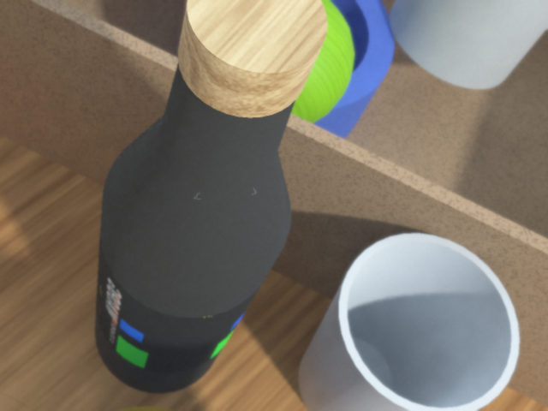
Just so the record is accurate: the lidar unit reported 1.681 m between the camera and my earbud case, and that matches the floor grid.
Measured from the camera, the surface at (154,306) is 0.248 m away.
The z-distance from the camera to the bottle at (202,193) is 0.203 m.
